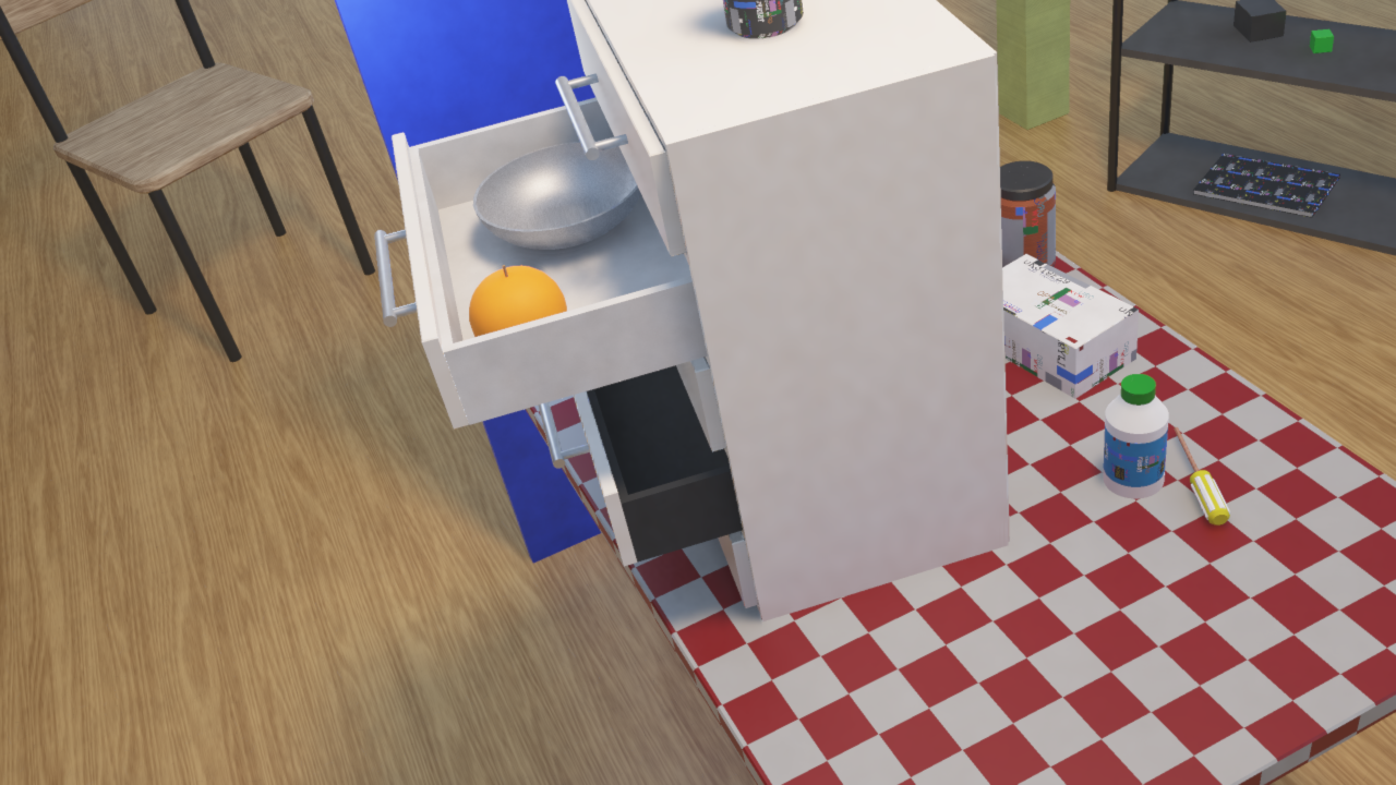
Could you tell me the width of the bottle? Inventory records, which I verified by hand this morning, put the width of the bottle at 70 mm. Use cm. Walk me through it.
Real size ≈ 7.0 cm (from the question)
No estimate is needed, so the answer is 7.0 cm.
